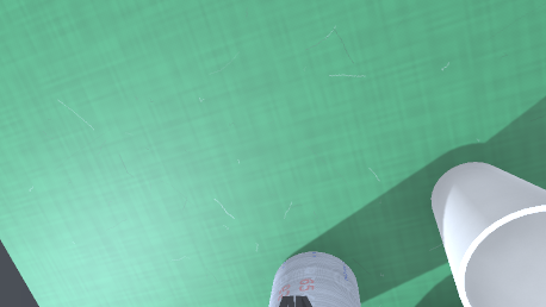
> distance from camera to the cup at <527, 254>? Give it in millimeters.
240 mm
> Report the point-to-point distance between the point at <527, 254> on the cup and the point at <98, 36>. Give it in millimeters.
310 mm
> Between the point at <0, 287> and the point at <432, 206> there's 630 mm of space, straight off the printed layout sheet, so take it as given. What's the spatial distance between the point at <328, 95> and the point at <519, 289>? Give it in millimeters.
158 mm
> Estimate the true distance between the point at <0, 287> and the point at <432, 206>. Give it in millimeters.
630 mm
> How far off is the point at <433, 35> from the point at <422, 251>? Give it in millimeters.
150 mm
